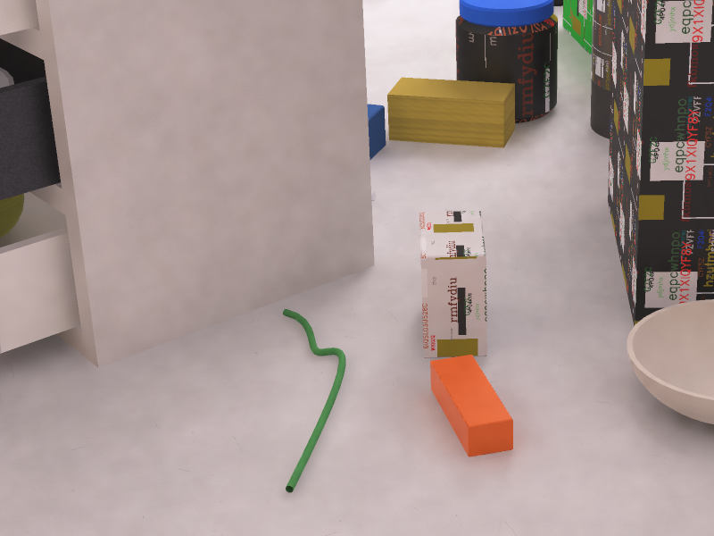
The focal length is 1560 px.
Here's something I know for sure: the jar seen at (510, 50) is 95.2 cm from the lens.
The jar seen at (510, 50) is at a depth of 95.2 cm.
